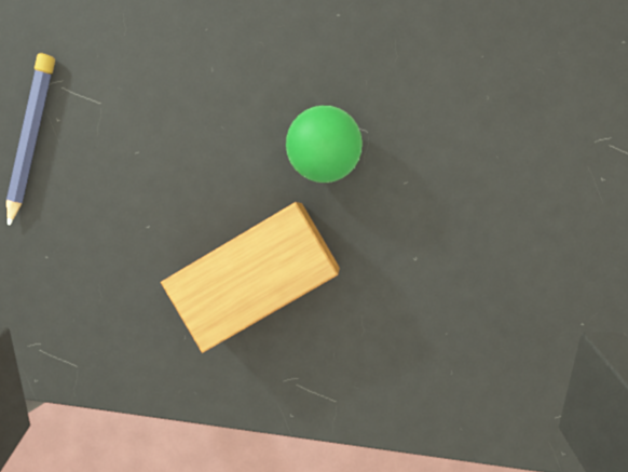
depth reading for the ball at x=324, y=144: 27.5 centimetres.
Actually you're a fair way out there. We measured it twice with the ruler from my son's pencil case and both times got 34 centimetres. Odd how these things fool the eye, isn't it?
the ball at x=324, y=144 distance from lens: 34 centimetres.
